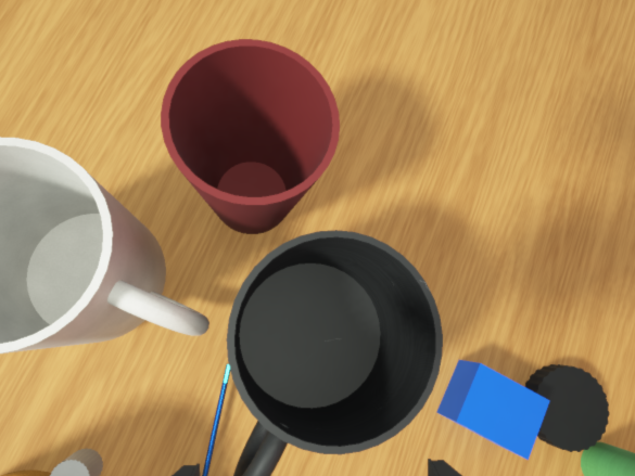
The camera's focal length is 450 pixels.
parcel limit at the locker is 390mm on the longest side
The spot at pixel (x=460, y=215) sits 295mm from the camera.
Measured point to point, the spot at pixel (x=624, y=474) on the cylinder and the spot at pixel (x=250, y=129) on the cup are 277mm apart.
